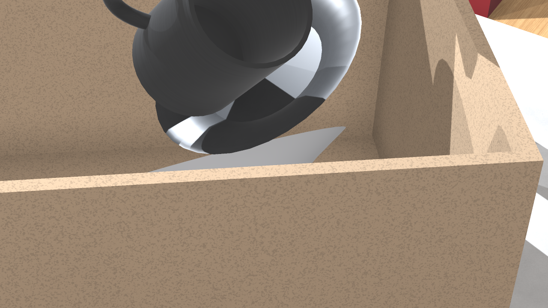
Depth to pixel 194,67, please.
30 inches.
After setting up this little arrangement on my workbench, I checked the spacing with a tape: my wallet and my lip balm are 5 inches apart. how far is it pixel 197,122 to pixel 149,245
7 inches.
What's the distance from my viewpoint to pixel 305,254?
28 inches.
